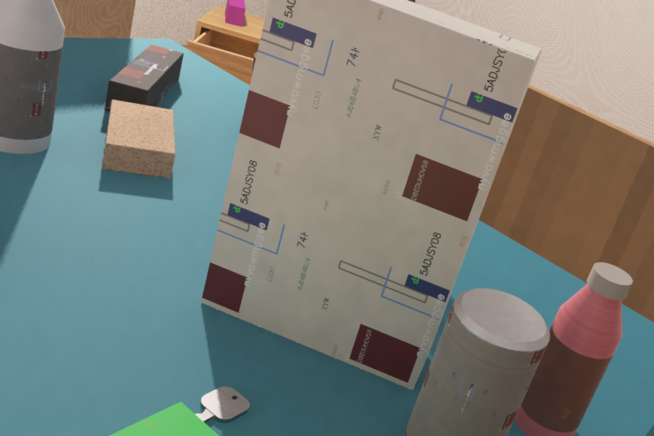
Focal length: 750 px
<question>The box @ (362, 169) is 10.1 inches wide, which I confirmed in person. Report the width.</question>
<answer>10.1 inches</answer>
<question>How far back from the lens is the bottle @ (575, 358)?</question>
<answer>30 inches</answer>
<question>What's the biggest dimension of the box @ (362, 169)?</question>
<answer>15.1 inches</answer>
